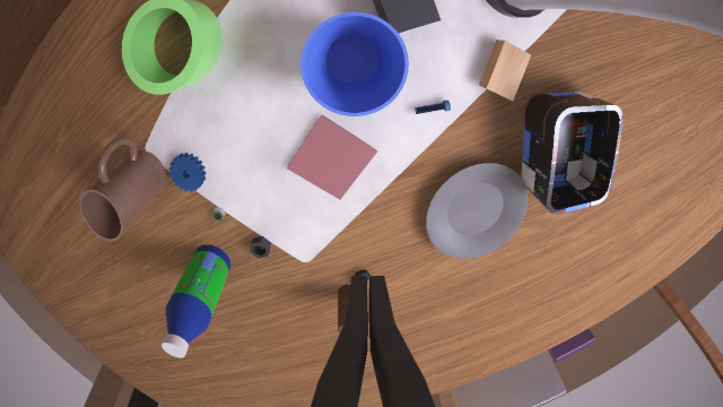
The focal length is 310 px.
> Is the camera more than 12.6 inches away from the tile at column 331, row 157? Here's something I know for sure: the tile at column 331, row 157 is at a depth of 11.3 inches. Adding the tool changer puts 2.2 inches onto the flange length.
No
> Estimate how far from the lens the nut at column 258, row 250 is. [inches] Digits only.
13.3
